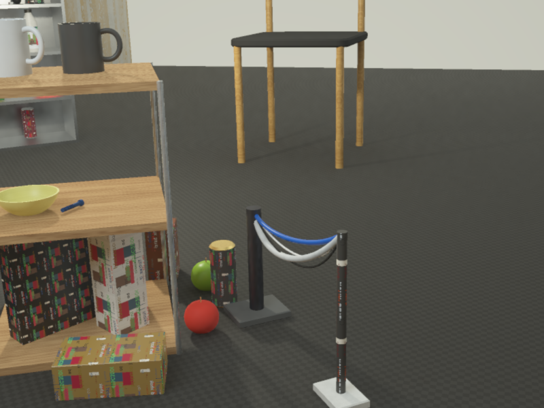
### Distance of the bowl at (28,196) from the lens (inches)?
That's 50.9 inches.

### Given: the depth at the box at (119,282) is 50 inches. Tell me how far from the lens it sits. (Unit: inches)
It's 50 inches away.

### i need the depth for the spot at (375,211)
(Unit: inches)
That's 79.7 inches.

